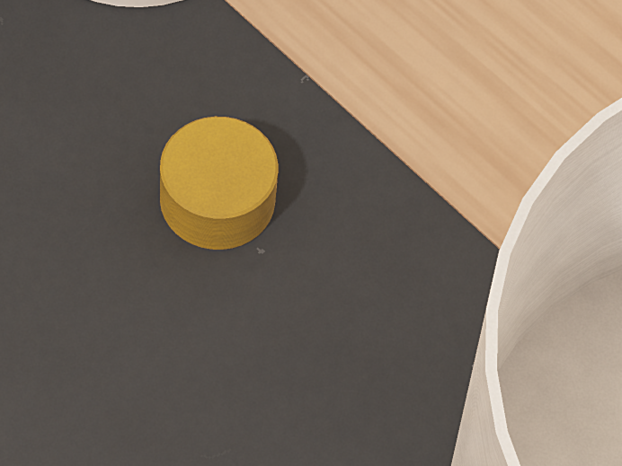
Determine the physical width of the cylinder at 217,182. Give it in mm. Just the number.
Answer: 36
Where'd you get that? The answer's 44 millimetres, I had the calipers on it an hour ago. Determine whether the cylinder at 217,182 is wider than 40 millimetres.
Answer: Yes
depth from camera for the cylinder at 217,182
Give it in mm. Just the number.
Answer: 855
